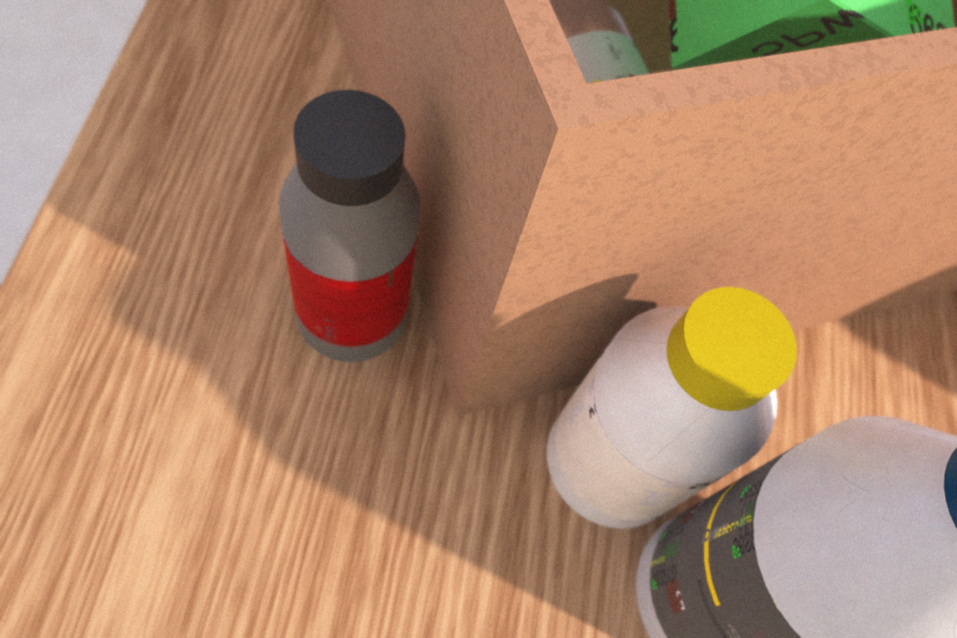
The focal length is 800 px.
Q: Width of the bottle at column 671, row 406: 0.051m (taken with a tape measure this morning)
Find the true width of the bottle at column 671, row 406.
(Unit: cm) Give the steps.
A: Real span = 5.1 cm (as stated)
There's nothing to calculate: the width is 5.1 cm.
